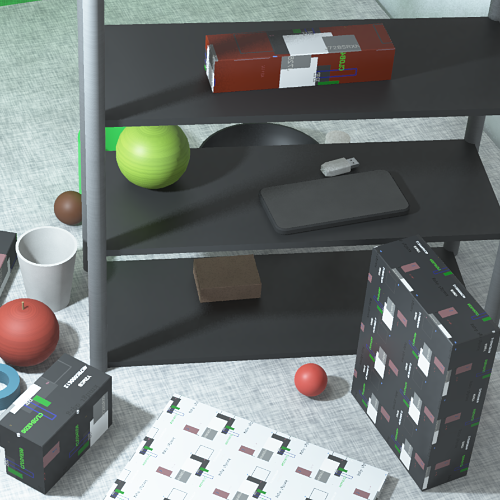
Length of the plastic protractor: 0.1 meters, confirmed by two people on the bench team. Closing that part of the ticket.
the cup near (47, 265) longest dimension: 0.09 meters
